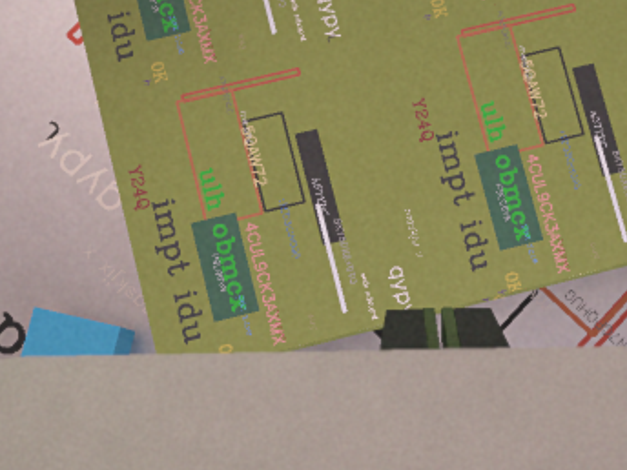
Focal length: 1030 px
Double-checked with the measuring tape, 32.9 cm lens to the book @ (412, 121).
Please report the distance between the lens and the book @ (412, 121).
32.9 cm from the camera.
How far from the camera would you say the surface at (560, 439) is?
That's 6.6 cm.
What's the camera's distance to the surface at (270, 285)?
32.1 cm from the camera.
